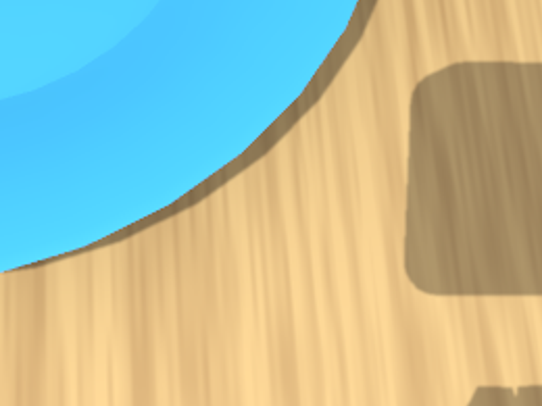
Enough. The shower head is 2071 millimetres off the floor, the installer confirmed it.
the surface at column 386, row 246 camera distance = 196 millimetres
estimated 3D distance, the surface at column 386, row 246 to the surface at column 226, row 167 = 36 millimetres
